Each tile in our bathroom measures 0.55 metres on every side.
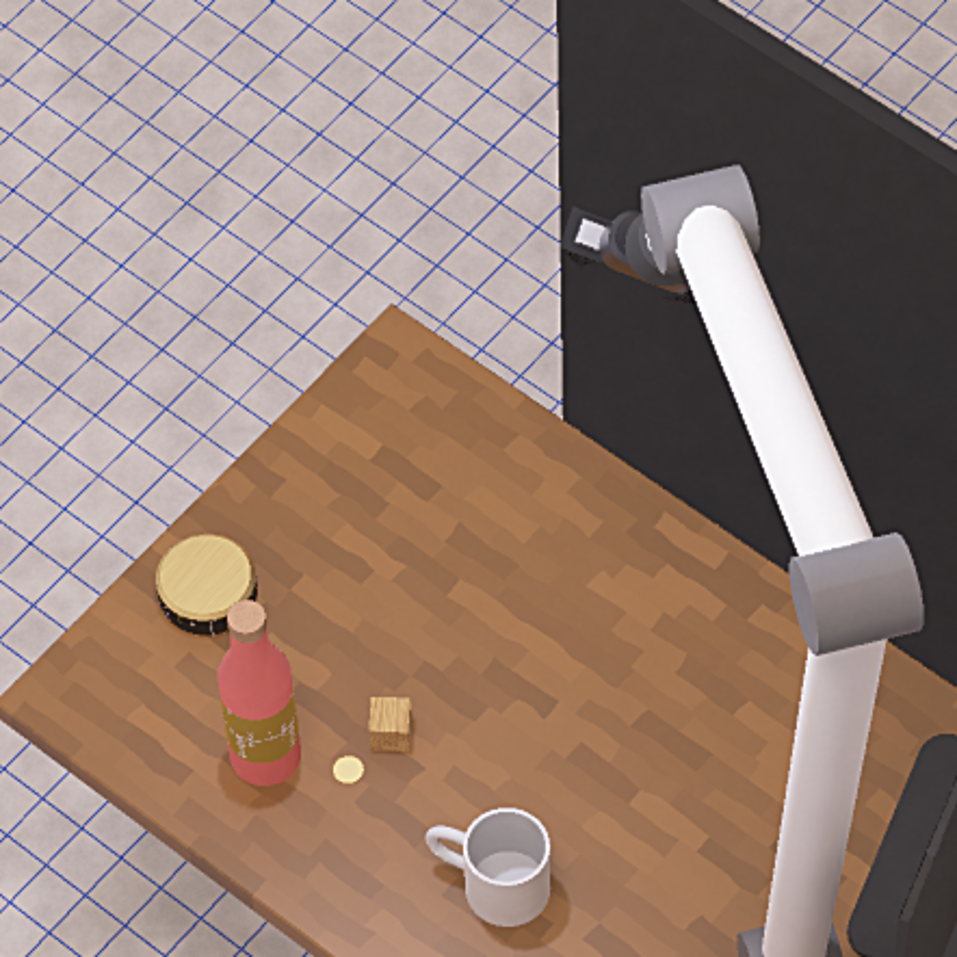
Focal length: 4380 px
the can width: 0.08 metres.
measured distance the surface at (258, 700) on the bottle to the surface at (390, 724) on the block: 0.15 metres.
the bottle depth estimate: 3.54 metres.
